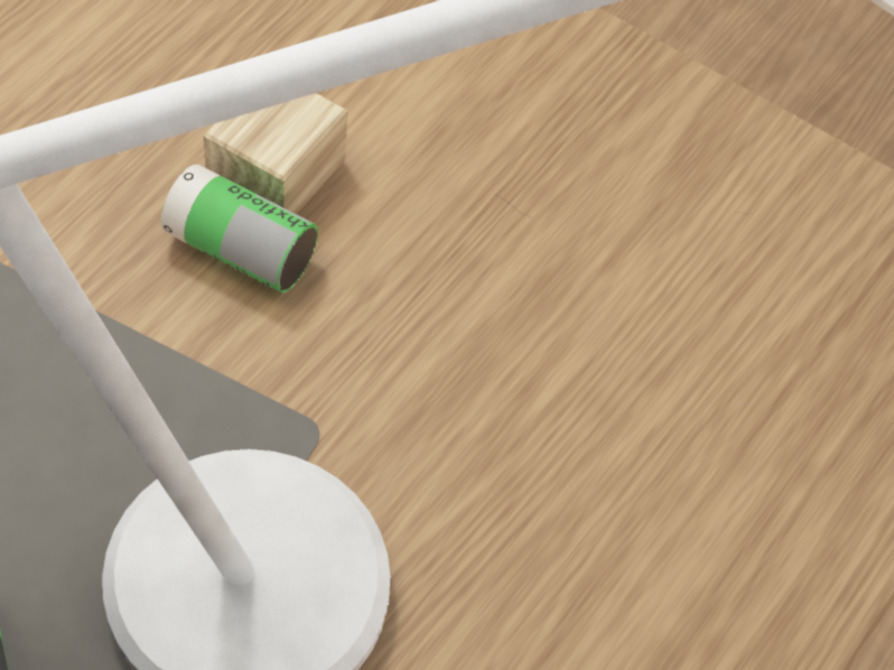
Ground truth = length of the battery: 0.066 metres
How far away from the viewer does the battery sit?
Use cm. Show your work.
Real size ≈ 6.6 cm (from the question)
Opposite edges: (170, 192), (307, 263)
Size in the image = √((307 - 170)² + (263 - 192)²) = 154 px
Focal length ≈ 1570 px
Depth = focal length · real size / size in the image = 1570 · 6.6 / 154 = 67.3 cm
